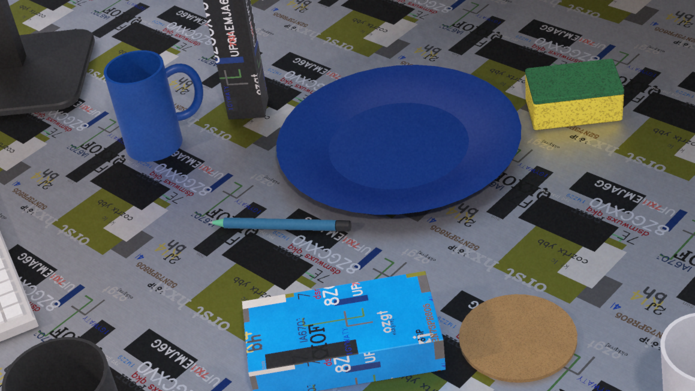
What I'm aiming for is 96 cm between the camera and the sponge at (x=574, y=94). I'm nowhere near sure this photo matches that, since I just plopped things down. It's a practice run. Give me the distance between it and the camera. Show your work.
Actual size ≈ 10.1 cm
Edge pixels: (526, 100), (623, 88)
Size in pixels = √((623 - 526)² + (100 - 88)²) = 98 px
Focal length ≈ 1190 px
Depth = focal length · actual size / size in pixels = 1190 · 10.1 / 98 = 122.6 cm
